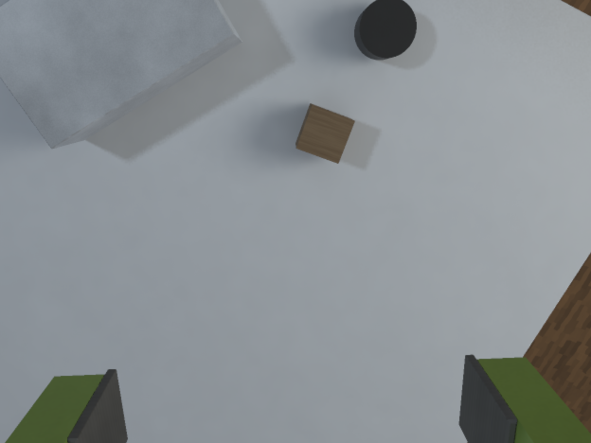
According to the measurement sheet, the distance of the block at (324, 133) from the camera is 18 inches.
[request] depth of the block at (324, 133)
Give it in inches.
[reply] 18 inches
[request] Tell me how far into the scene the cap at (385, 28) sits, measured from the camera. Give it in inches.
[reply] about 17.3 inches
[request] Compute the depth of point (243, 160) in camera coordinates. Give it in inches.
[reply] about 20 inches
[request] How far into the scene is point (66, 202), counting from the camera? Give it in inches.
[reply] about 20.3 inches
